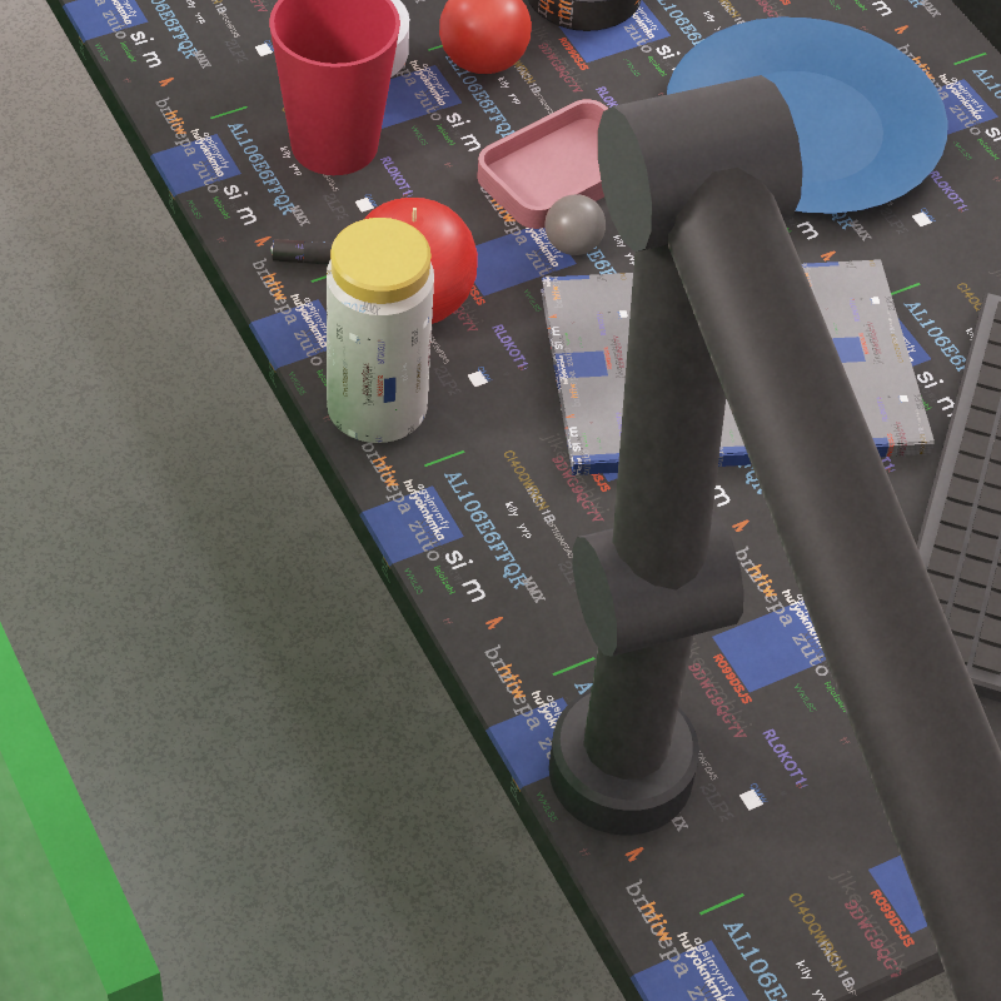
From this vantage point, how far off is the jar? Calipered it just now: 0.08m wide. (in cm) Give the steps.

True size: about 8.0 cm, as given
Edges: (327, 330), (431, 330)
Size in the image = 431 - 327 = 104 px
Focal length: about 2380 px
Distance from the camera = focal length * true size / size in the image = 2380 * 8.0 / 104 = 183.1 cm
